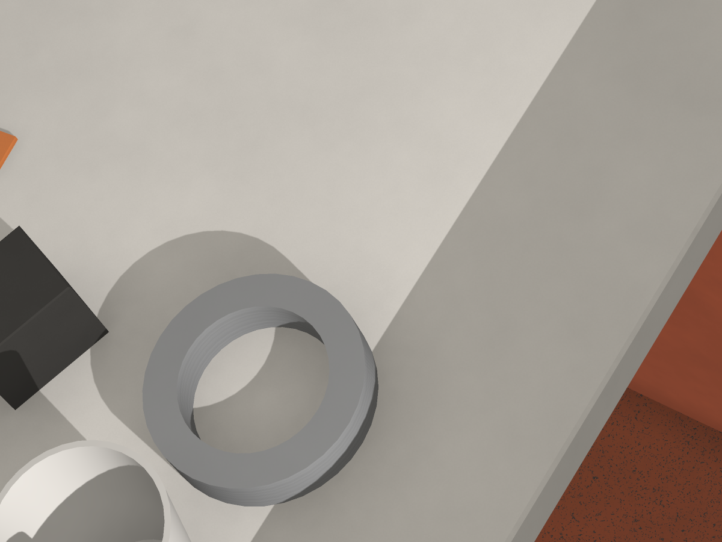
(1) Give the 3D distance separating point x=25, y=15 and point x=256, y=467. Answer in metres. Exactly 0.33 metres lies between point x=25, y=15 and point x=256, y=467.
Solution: 0.33
